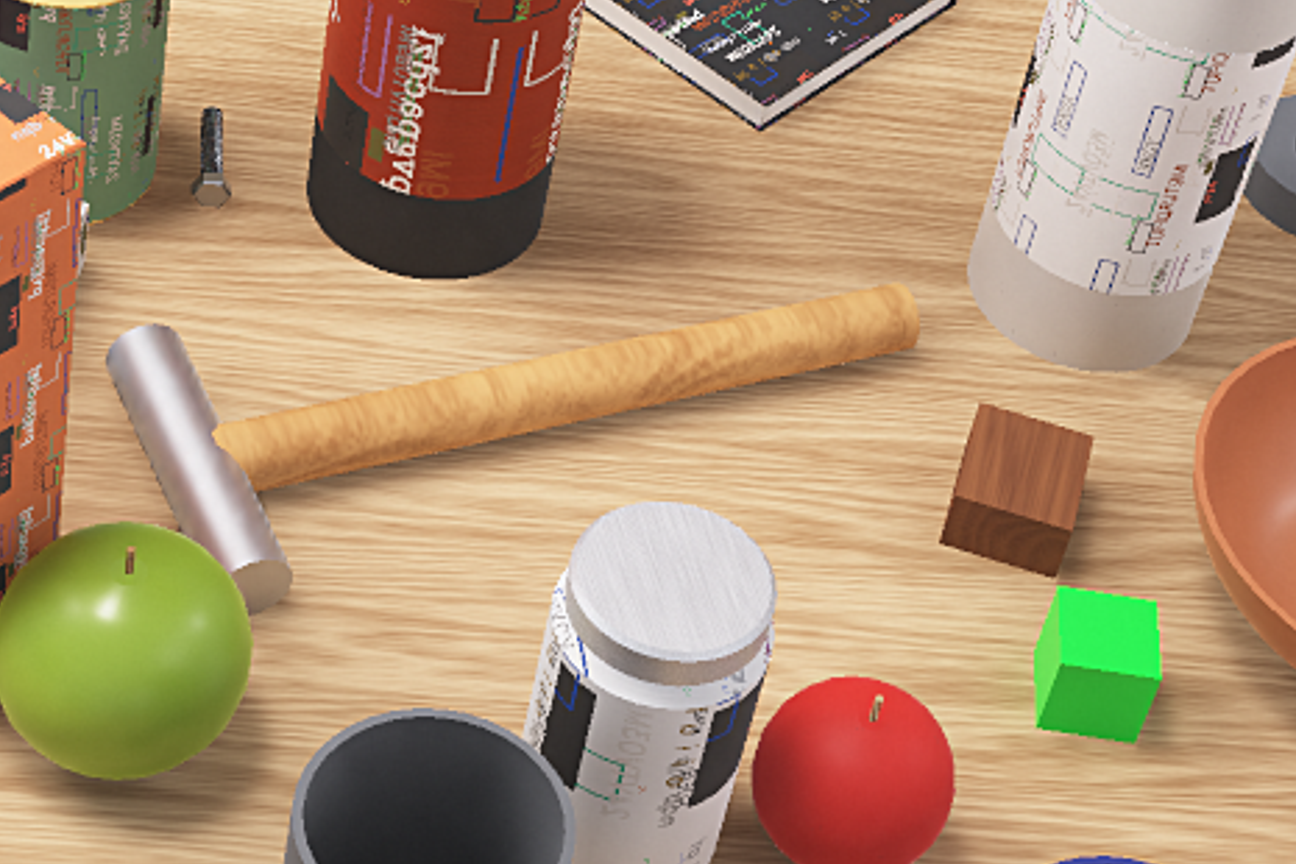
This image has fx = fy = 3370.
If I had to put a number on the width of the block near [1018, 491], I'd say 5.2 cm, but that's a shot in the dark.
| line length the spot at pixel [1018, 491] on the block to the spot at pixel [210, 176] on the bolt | 31.3 cm |
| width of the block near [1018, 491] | 4.2 cm |
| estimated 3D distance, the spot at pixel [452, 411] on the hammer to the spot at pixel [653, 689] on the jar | 20.7 cm |
